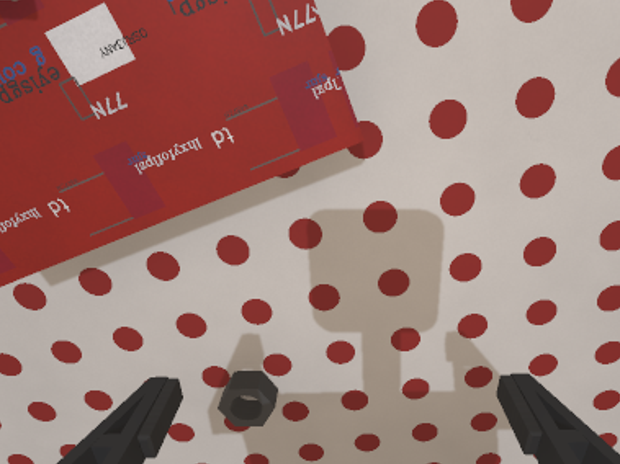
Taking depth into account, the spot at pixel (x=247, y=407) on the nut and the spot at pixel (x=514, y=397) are 11.5 centimeters apart.
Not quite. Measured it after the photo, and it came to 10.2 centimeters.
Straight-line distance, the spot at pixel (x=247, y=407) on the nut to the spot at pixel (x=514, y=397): 10.2 centimeters.
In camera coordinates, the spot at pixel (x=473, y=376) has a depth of 13.8 centimeters.
